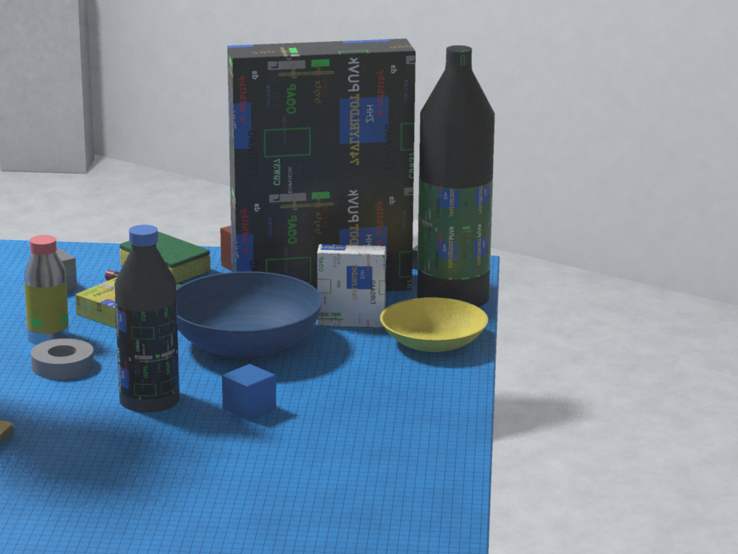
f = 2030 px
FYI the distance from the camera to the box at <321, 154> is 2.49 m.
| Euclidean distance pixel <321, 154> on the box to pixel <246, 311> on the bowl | 0.21 m. |
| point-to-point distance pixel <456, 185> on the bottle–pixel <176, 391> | 0.44 m. |
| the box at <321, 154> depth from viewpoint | 2.49 m. |
